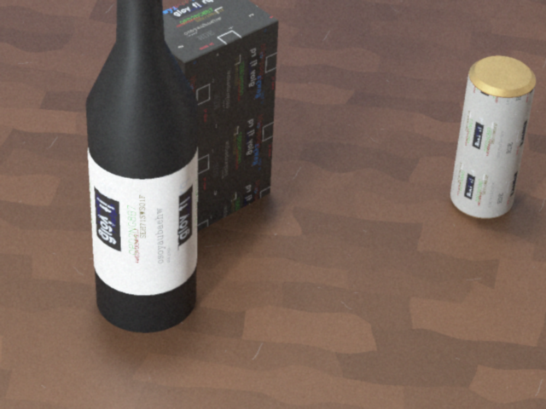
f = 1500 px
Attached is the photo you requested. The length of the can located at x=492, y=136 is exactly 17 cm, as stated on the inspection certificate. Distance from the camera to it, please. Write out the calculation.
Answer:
Actual span = 17.0 cm (from the question)
Opposite edges: (475, 217), (506, 56)
Span in pixels = sqrt((506 - 475)^2 + (217 - 56)^2) = 164 px
Depth = focal length * actual span / span in pixels = 1500 * 17.0 / 164 = 155.5 cm
